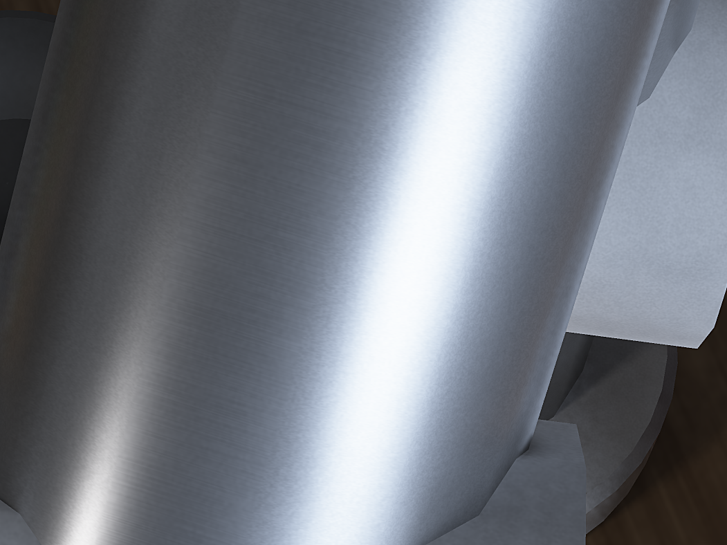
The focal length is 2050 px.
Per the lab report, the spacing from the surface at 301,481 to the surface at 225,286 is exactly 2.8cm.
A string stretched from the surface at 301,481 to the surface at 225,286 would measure 2.8cm.
